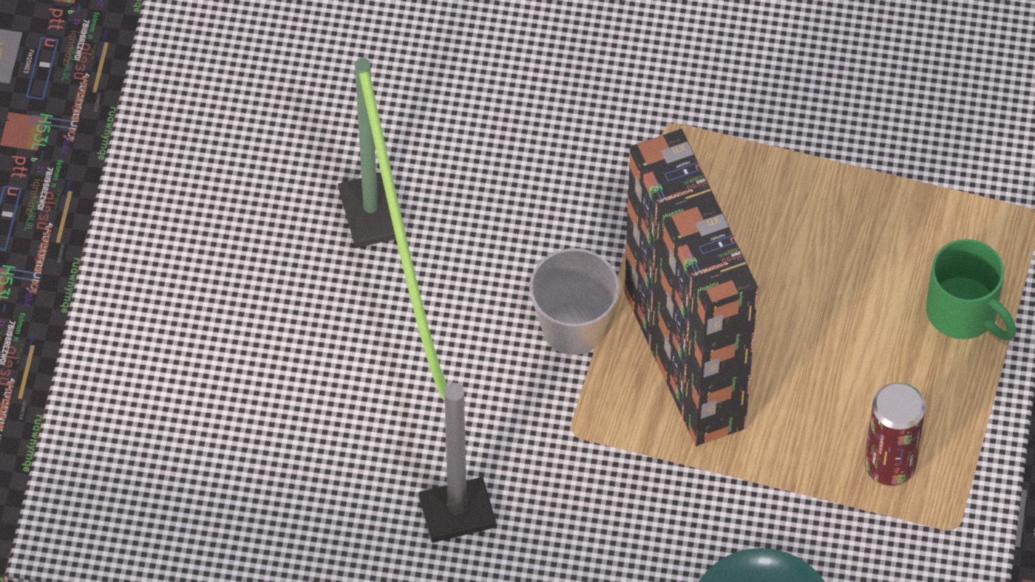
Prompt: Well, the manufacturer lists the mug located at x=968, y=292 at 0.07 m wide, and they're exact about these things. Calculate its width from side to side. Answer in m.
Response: 0.07 m, as you mentioned.

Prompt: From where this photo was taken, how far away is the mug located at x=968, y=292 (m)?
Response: The camera is 4.62 m from the mug located at x=968, y=292.

